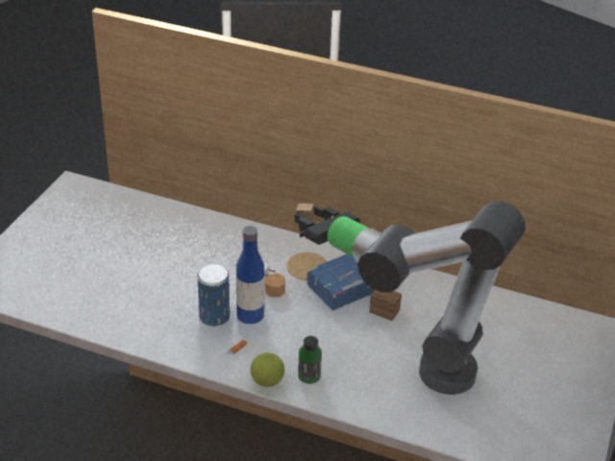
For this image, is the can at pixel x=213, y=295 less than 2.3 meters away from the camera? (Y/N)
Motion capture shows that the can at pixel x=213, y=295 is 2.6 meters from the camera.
N
